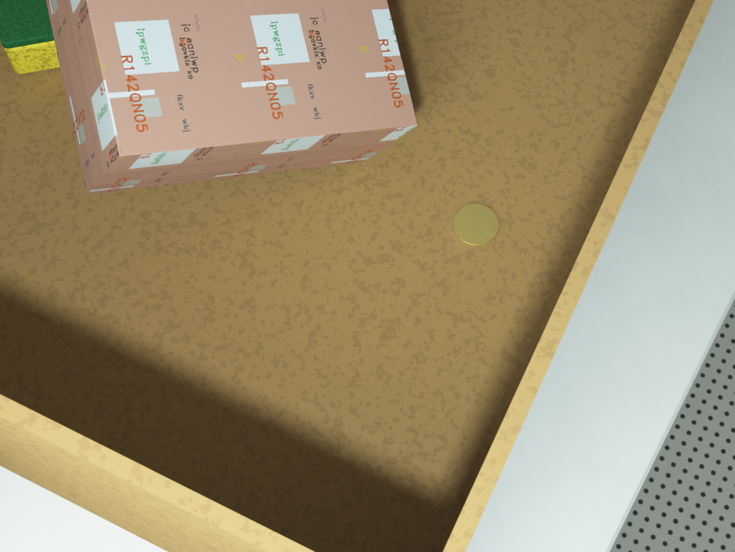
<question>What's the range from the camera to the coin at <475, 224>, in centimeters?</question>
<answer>About 63 centimetres</answer>
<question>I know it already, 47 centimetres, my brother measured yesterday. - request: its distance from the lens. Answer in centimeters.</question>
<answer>47 centimetres</answer>
